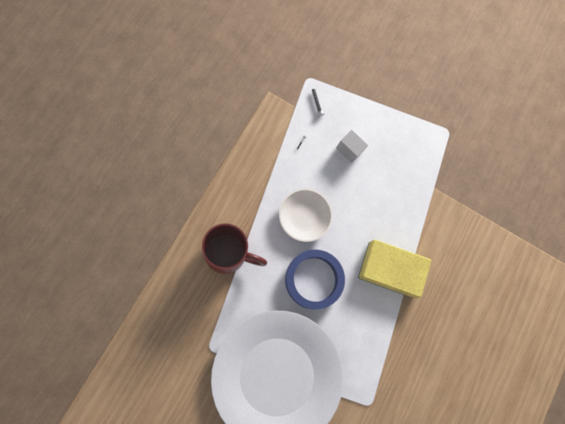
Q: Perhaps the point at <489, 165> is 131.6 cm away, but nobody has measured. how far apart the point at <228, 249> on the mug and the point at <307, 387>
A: 26.9 cm.
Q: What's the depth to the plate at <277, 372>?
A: 84.9 cm.
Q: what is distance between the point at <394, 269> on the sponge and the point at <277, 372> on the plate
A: 26.5 cm.
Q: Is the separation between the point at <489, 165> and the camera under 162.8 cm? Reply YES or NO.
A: NO.
